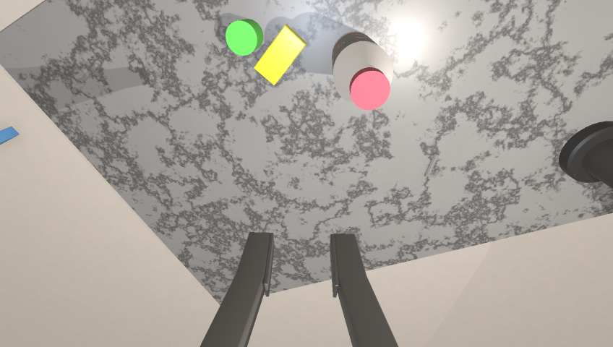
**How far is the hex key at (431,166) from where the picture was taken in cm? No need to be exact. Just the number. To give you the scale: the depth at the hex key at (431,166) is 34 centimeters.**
34

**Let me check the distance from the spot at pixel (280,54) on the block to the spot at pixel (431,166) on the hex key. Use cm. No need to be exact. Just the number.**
21

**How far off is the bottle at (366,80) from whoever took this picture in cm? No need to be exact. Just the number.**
17

